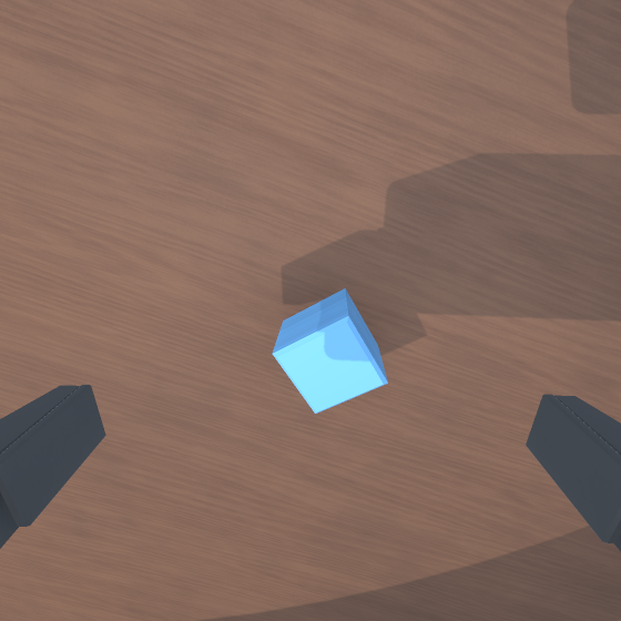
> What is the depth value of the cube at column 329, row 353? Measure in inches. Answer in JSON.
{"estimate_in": 4}
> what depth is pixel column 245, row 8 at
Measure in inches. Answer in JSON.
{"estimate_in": 3.6}
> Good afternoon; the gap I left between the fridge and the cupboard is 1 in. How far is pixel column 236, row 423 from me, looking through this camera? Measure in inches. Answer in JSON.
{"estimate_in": 6}
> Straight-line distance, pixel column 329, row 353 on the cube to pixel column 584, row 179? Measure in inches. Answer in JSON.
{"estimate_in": 4}
